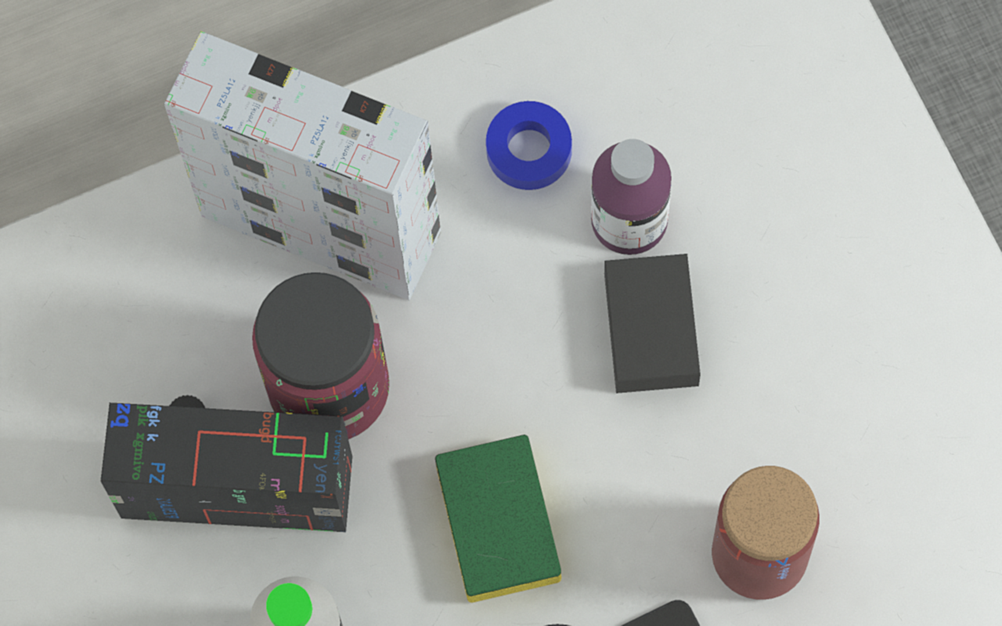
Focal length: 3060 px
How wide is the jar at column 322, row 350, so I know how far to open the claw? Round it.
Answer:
9 centimetres
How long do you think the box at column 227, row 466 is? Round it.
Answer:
18 centimetres
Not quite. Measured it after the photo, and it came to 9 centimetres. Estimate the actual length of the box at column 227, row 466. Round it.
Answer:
9 centimetres
